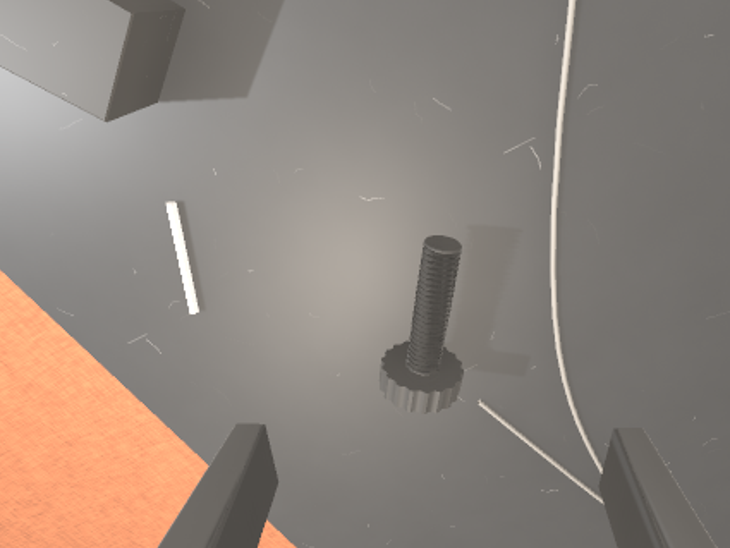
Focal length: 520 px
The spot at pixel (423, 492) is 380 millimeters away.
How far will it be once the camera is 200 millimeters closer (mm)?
180 millimeters.
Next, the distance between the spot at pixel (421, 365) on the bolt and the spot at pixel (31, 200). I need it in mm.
227 millimeters.
